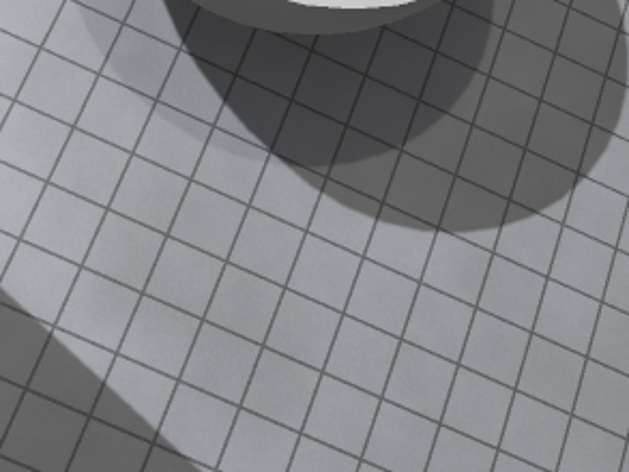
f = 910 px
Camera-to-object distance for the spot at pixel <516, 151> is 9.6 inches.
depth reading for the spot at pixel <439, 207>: 9.2 inches
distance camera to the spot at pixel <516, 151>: 9.6 inches
